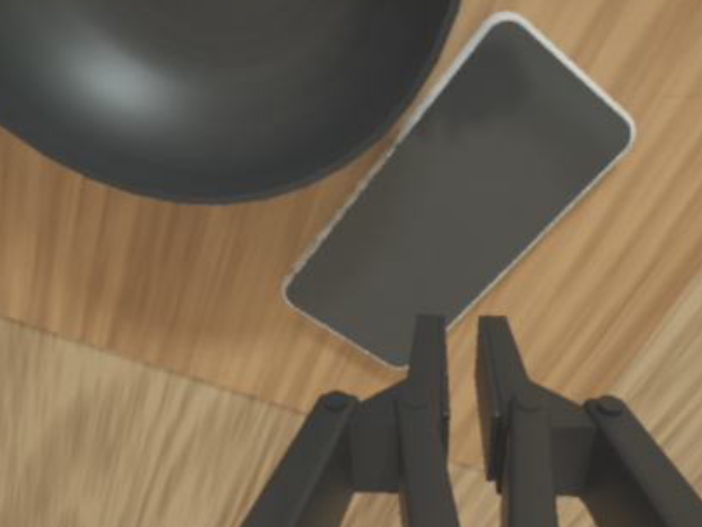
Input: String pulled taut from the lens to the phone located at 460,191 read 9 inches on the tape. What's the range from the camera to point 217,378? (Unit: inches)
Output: 11.7 inches
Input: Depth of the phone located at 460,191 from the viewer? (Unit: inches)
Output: 9 inches
